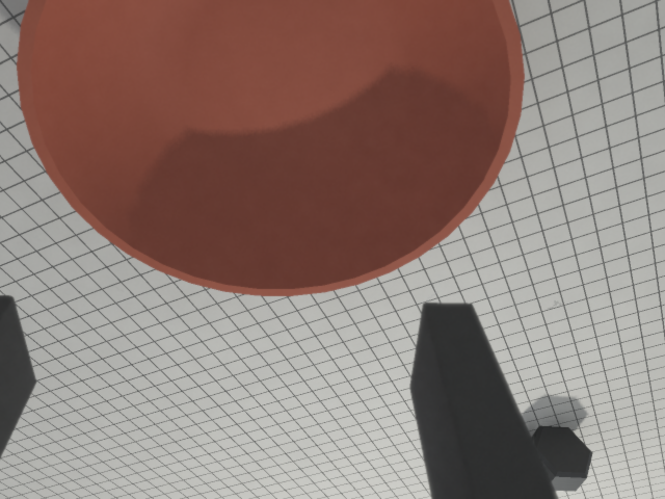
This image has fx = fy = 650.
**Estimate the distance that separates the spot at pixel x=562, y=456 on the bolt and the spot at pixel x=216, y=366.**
~15.7 centimetres

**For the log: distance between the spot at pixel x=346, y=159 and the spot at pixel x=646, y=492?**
~27.9 centimetres

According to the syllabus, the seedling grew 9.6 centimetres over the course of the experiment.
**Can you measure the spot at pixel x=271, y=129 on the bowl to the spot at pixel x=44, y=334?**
~13 centimetres

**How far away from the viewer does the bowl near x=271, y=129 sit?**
~18.2 centimetres

